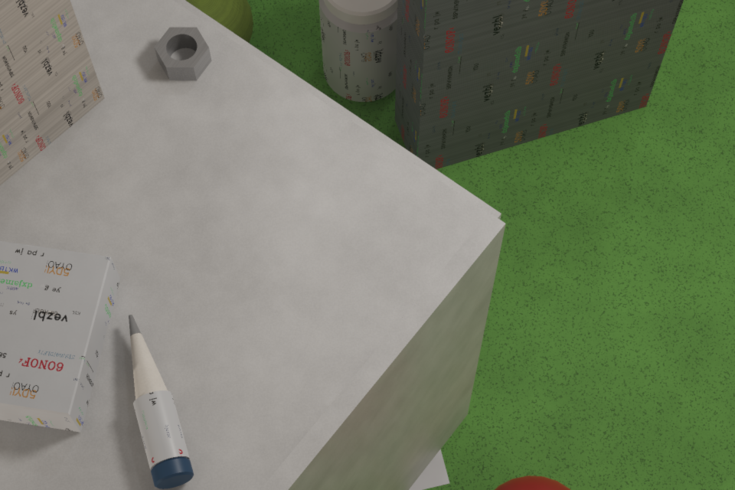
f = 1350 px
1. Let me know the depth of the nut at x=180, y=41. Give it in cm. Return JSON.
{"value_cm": 73.6}
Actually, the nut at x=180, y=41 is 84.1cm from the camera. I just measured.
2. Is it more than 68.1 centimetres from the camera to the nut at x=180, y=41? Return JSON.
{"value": true}
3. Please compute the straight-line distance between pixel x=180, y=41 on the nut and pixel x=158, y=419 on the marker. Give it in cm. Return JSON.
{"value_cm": 25}
